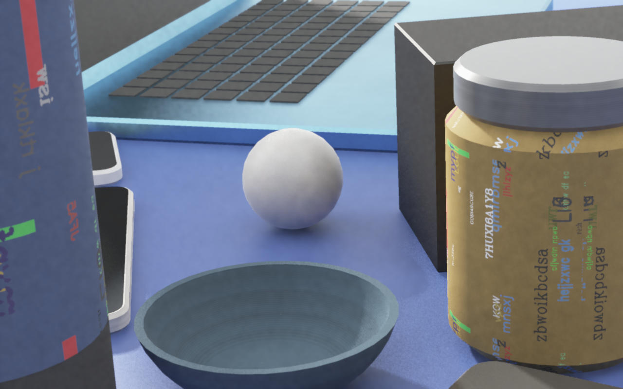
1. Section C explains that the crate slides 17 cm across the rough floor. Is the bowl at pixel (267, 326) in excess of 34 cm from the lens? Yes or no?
yes
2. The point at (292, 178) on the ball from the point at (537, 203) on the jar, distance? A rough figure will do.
15 cm
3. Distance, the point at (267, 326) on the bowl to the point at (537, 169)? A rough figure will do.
11 cm
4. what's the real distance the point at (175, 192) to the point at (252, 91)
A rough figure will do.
13 cm
